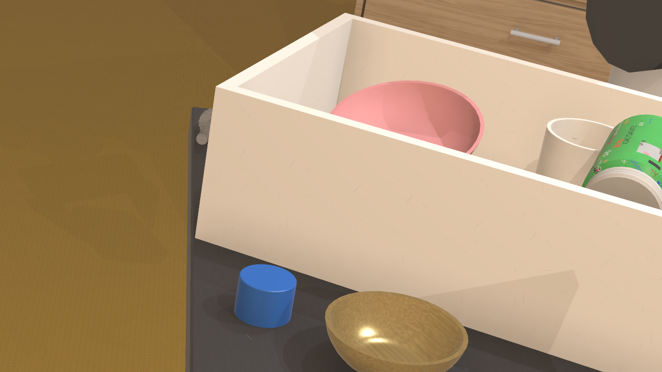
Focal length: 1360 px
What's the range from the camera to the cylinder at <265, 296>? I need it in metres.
0.891 meters

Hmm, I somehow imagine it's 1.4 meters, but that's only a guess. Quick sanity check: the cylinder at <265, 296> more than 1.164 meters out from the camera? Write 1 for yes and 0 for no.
0

